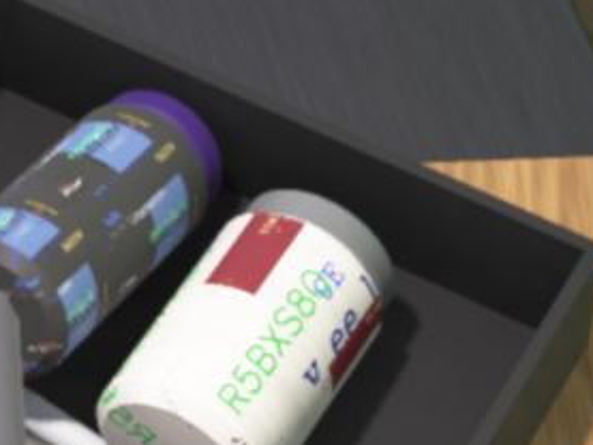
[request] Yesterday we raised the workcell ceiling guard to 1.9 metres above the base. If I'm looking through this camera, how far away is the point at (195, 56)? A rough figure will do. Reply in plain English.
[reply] Its depth is about 1.5 metres.
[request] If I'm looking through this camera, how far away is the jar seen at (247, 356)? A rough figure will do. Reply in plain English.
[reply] The jar seen at (247, 356) sits about 1.4 metres away.
